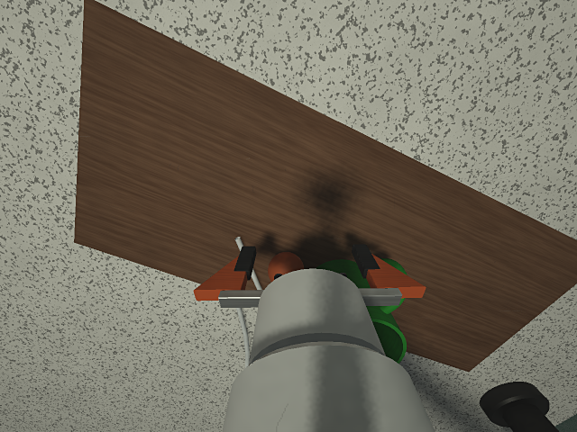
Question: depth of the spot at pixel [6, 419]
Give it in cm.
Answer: 37.9 cm

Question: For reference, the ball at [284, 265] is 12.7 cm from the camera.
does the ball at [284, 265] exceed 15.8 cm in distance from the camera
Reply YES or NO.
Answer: NO

